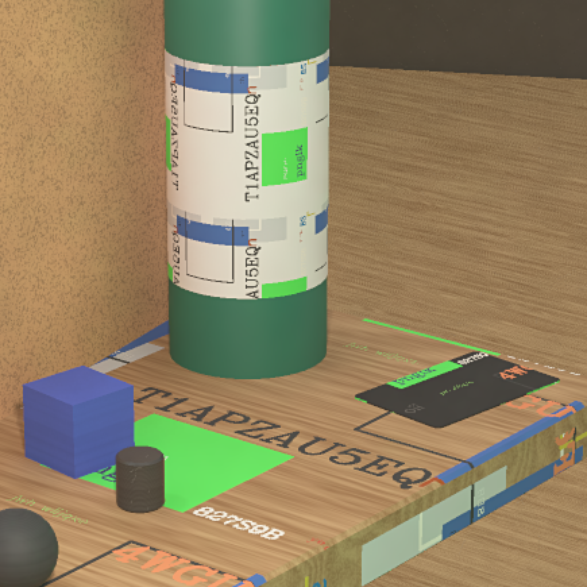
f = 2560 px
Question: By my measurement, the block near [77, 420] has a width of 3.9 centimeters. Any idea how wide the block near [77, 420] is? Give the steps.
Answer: Actual span = 3.9 cm, as given
There's nothing to calculate: the width is 3.9 cm.
